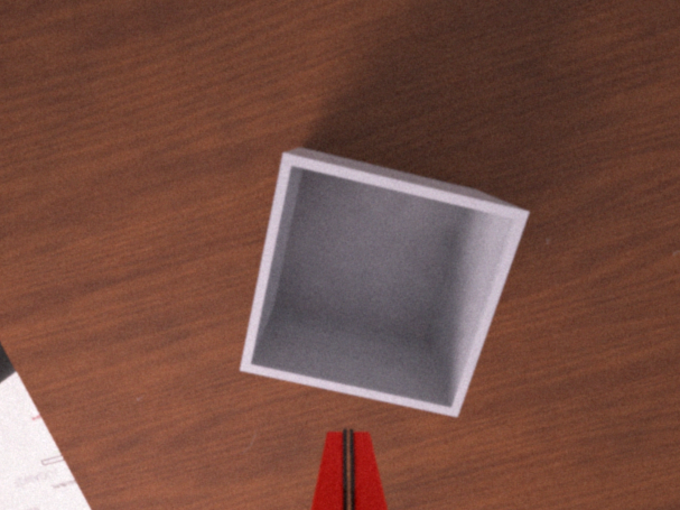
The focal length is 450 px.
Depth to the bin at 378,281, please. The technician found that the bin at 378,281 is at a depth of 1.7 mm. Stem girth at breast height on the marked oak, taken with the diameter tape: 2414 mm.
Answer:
About 261 mm, going by the photo. Is 1.7 mm a typo?
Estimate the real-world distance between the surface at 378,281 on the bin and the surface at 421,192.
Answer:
93 mm
